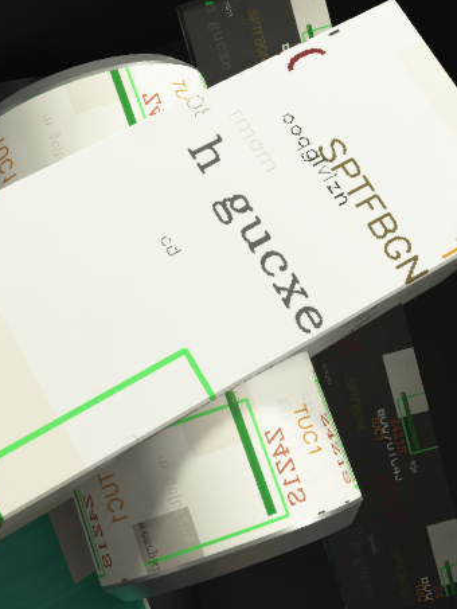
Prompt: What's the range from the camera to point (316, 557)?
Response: 0.43 meters.

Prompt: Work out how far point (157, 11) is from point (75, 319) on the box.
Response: 0.181 meters.

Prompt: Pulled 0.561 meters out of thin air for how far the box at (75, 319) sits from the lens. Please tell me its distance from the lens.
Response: 0.257 meters.

